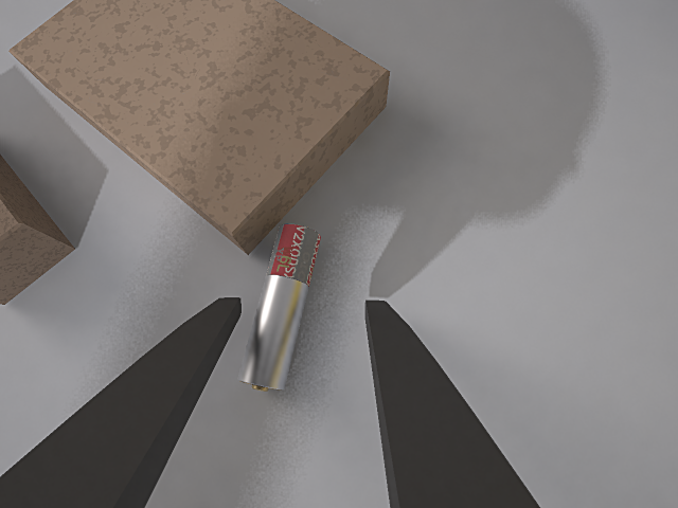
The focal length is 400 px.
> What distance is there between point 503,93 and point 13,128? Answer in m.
about 0.2 m
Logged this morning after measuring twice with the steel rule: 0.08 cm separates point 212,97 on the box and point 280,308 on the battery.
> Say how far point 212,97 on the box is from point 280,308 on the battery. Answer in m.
I think there's been a mix-up: it looks like 0.08 m, not 0.08 cm.
